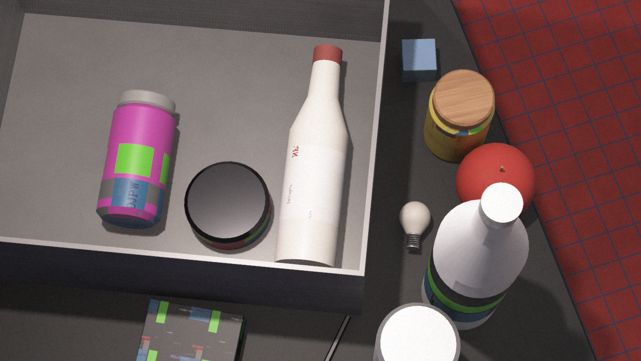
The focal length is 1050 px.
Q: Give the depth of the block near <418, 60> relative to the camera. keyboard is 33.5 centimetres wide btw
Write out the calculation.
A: True size: about 3.6 cm
Opposite edges: (400, 61), (435, 59)
Apparent size = sqrt((435 - 400)^2 + (61 - 59)^2) = 35 px
Distance from the camera = focal length * true size / apparent size = 1050 * 3.6 / 35 = 108.0 cm
